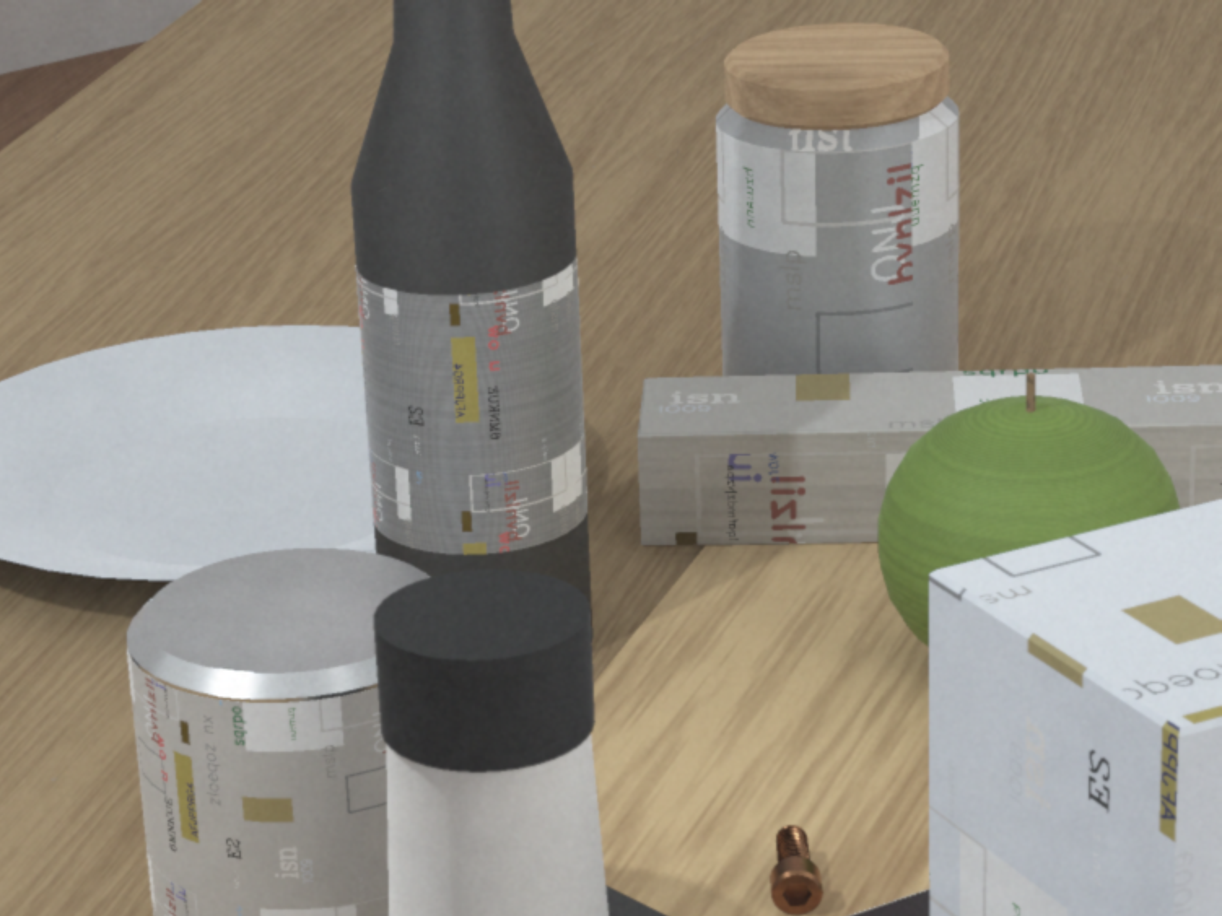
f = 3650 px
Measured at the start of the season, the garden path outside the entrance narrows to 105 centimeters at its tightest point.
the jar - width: 7 centimeters
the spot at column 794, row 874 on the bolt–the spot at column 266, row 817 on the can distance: 16 centimeters
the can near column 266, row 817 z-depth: 78 centimeters
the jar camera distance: 109 centimeters
